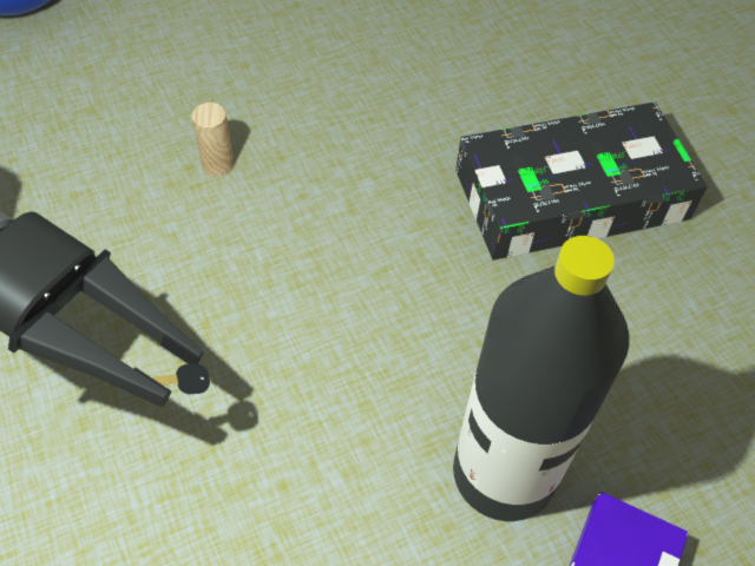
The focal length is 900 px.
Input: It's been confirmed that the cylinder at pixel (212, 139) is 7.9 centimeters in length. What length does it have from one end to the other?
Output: 7.9 centimeters.
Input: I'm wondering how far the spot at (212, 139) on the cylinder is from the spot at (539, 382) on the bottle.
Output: About 47.5 centimeters.
